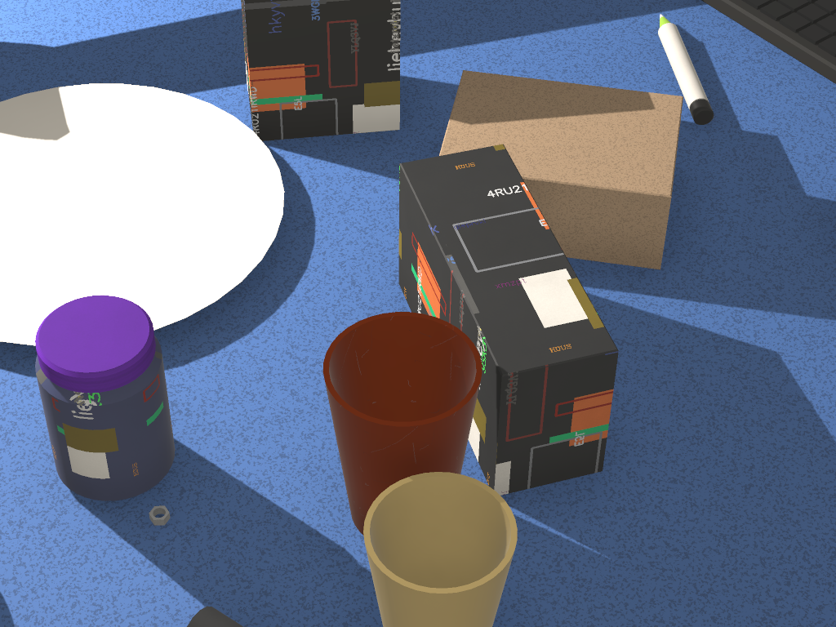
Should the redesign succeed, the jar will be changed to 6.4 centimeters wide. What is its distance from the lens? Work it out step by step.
Physical size ≈ 6.4 cm
Endpoints: (43, 408), (165, 387)
Apparent size = √((165 - 43)² + (408 - 387)²) = 124 px
Focal length ≈ 1680 px
Depth = focal length · physical size / apparent size = 1680 · 6.4 / 124 = 86.7 cm
